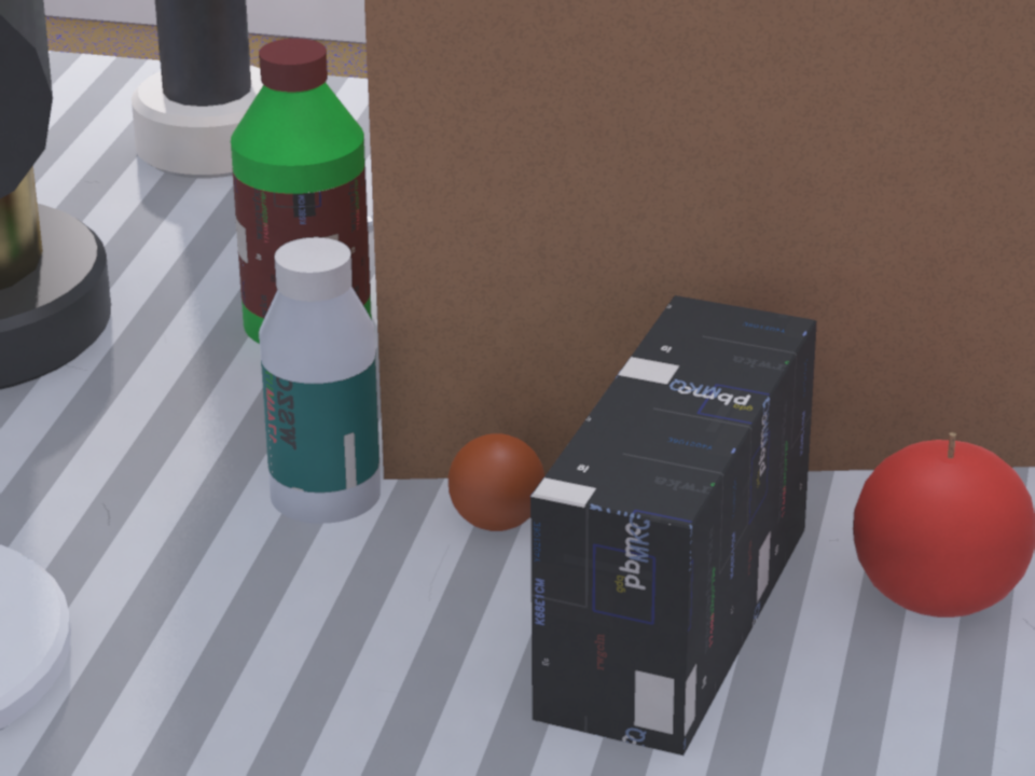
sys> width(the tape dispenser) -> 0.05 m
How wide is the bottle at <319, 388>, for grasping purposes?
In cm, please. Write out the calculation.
Depth ~ 104.6 cm
Edge pixels: (262, 383), (376, 377)
Apparent size = sqrt((376 - 262)**2 + (383 - 377)**2) = 114 px
Focal length ~ 2590 px
Actual size = depth * apparent size / focal length = 104.6 * 114 / 2590 = 4.6 cm
